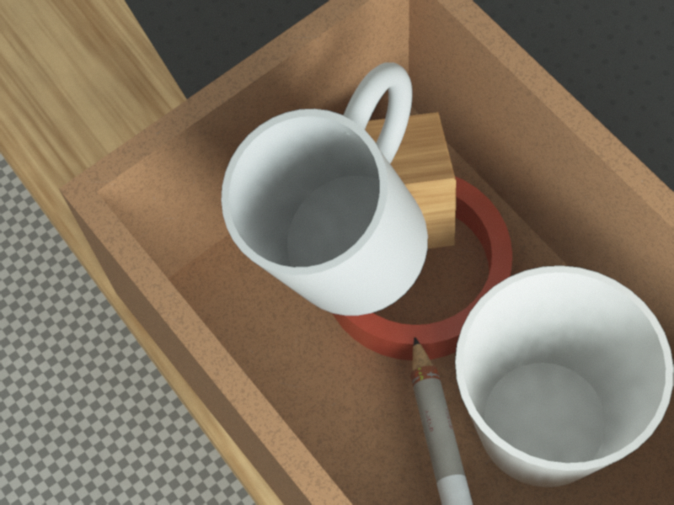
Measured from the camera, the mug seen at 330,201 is 22.8 inches away.
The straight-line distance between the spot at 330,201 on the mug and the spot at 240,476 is 5.7 inches.
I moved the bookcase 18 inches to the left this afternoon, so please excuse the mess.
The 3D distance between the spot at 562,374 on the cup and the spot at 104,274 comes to 9.5 inches.
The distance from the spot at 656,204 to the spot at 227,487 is 36.1 inches.
